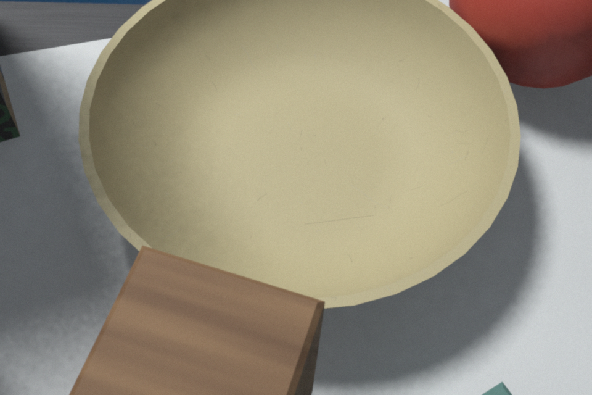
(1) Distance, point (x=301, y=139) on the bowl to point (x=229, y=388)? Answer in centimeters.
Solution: 12 cm.
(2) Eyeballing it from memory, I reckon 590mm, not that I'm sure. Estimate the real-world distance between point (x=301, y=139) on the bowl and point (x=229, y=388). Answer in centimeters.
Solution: 12 cm.
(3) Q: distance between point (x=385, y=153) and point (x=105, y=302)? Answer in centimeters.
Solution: 10 cm.
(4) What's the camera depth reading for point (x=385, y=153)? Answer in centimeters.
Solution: 25.3 cm.
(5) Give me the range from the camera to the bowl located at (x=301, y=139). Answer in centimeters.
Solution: 25.5 cm.
